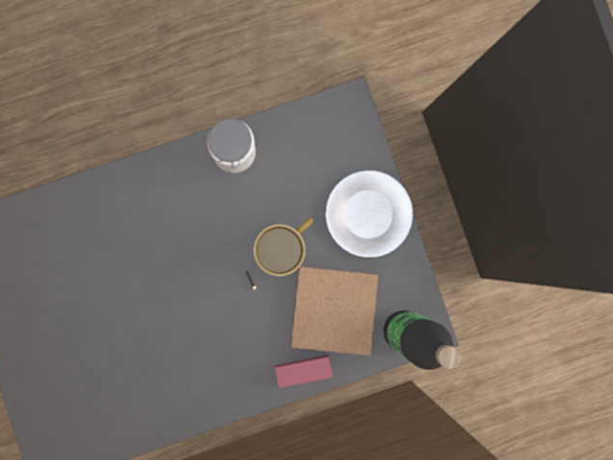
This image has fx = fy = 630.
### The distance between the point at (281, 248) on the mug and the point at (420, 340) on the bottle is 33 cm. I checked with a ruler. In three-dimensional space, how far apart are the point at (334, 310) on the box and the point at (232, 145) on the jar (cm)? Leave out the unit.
35.3

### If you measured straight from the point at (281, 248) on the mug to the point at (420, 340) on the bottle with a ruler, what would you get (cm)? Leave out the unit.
33

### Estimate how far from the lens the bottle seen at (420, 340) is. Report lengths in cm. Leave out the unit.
96.1

